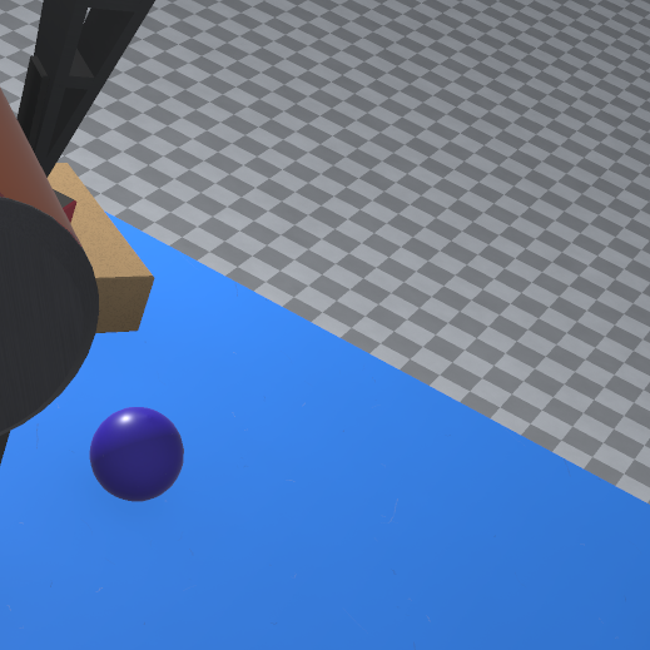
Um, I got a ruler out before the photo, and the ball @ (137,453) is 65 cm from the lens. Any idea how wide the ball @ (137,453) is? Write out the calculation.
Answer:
Distance ≈ 65.0 cm, as given
Edge pixels: (90, 454), (183, 454)
Size in pixels = 183 − 90 = 93 px
Focal length ≈ 2090 px
True size = distance × size in pixels ÷ focal length = 65.0 × 93 ÷ 2090 = 2.9 cm
